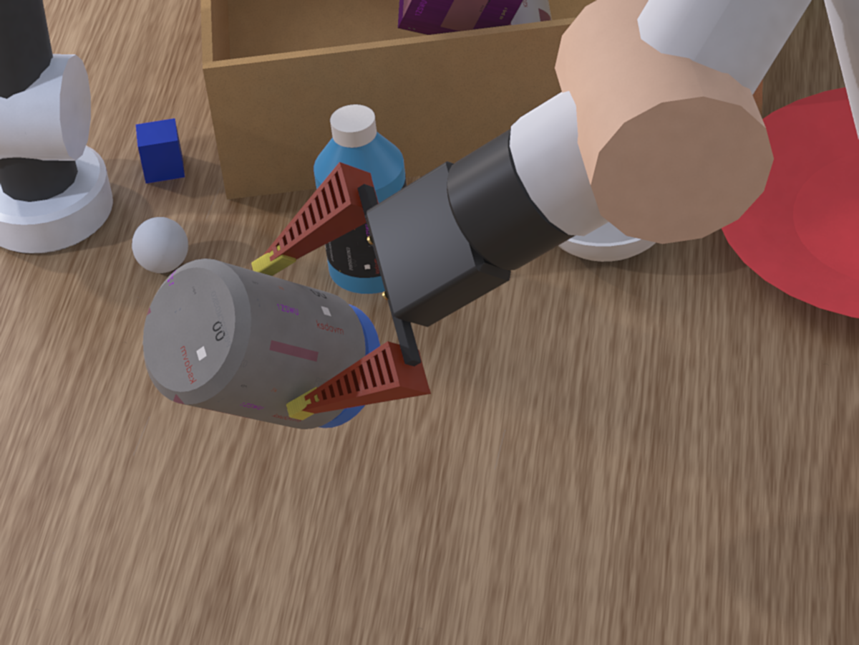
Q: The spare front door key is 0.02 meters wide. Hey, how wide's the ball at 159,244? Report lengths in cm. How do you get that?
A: Depth ≈ 162.0 cm
Endpoints: (132, 245), (187, 245)
Size in the image = 187 − 132 = 55 px
Focal length ≈ 2290 px
Actual size = depth × size in the image ÷ focal length = 162.0 × 55 ÷ 2290 = 3.9 cm
